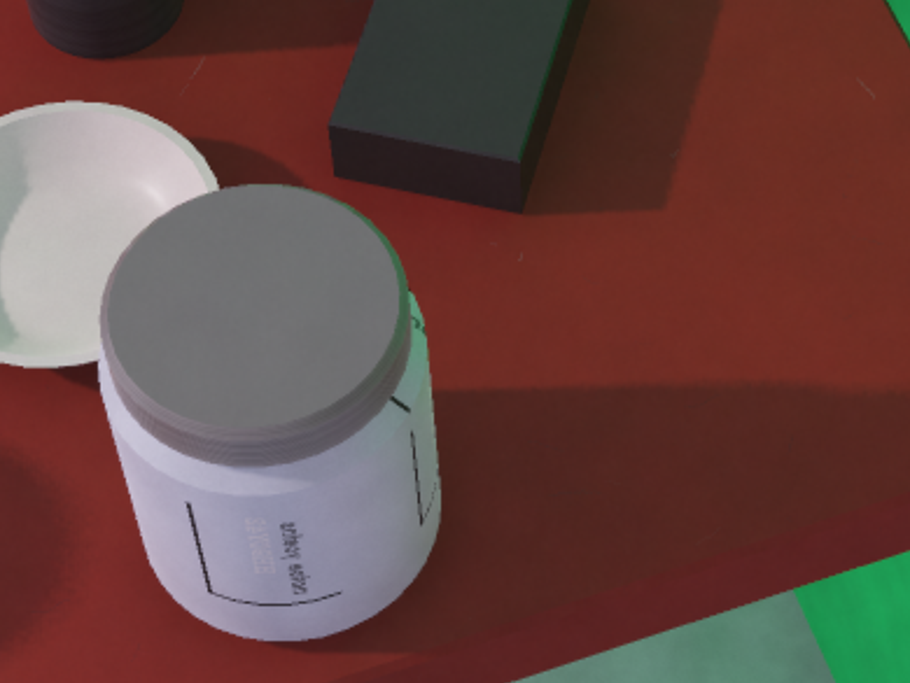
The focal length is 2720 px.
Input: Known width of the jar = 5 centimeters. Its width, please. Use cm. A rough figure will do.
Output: 5
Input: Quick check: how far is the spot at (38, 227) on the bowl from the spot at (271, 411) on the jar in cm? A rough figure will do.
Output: 12
